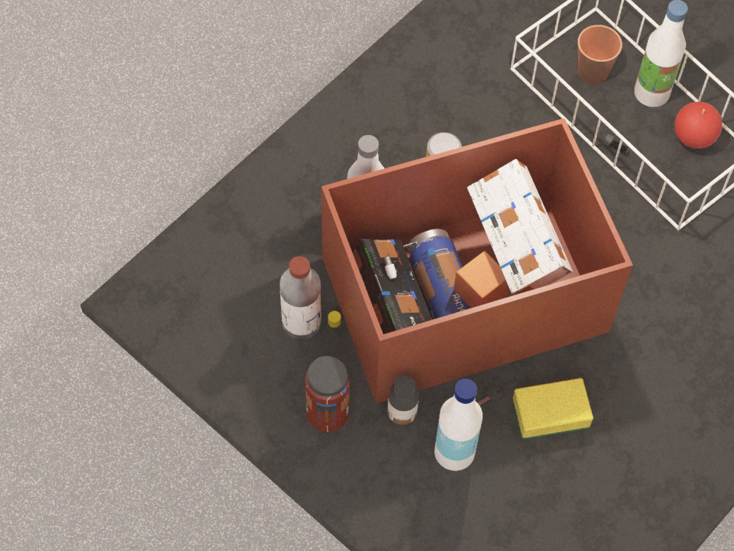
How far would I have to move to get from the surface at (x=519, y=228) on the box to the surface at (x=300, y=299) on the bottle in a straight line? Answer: ~0.34 m.
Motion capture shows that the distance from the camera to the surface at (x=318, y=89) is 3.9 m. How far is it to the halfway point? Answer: 1.95 m.
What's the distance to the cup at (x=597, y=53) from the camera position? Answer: ~2.82 m.
